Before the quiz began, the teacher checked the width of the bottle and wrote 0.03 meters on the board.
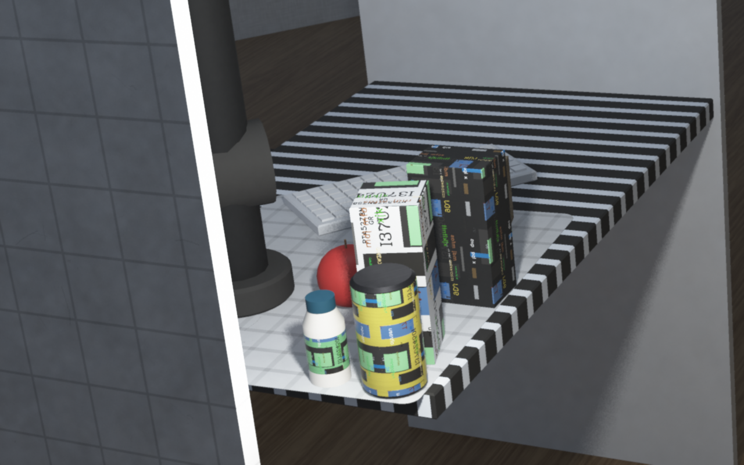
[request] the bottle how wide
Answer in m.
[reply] 0.03 meters.
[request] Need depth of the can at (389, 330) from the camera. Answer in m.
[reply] 1.21 meters.
